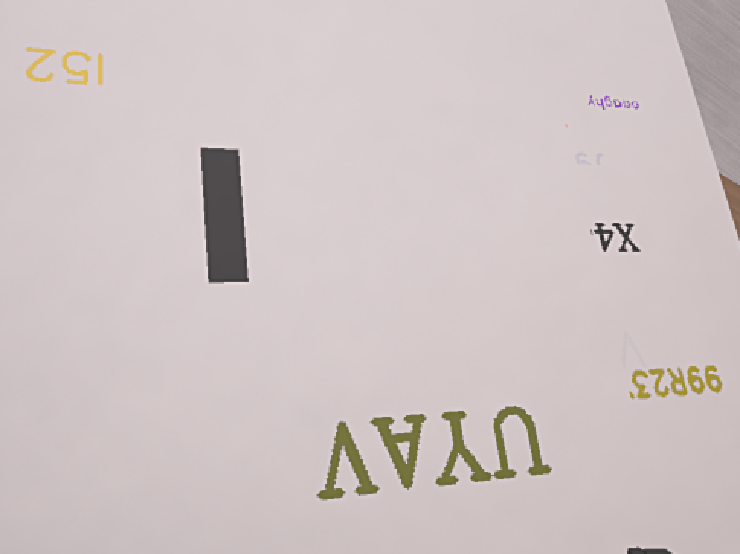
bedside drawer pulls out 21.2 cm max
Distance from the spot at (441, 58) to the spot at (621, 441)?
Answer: 11.1 cm
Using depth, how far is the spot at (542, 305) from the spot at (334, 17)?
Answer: 9.4 cm
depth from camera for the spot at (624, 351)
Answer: 17.1 cm
